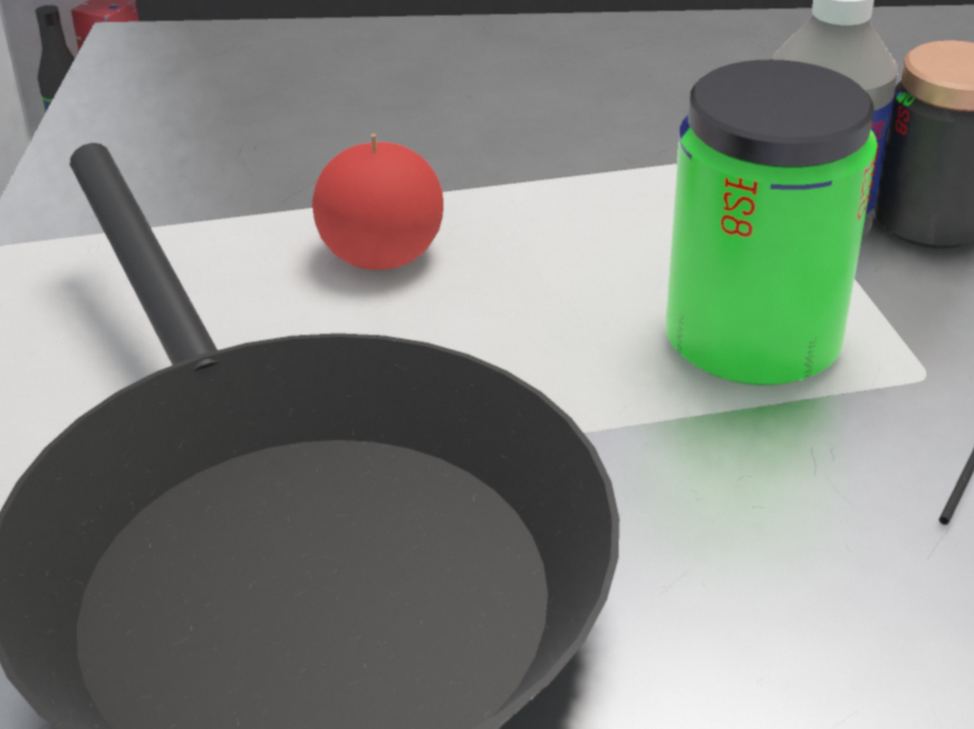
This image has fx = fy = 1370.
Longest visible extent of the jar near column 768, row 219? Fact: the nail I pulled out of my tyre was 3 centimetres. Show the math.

Depth ≈ 64.3 cm
Edges: (737, 381), (790, 60)
Apparent size = √((790 − 737)² + (381 − 60)²) = 325 px
True size = depth × apparent size / focal length = 64.3 × 325 / 1370 = 15.3 cm
